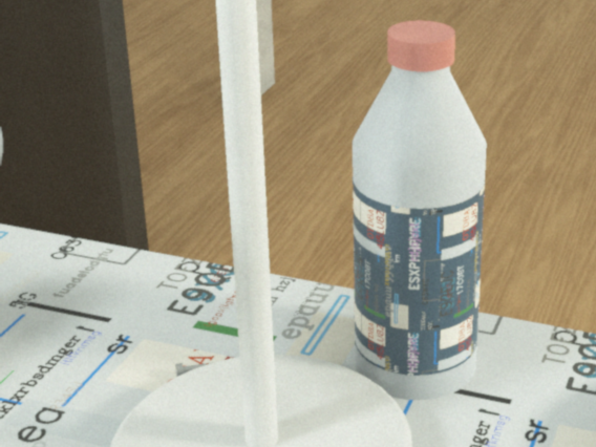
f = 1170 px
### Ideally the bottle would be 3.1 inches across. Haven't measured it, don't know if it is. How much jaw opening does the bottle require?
2.4 inches

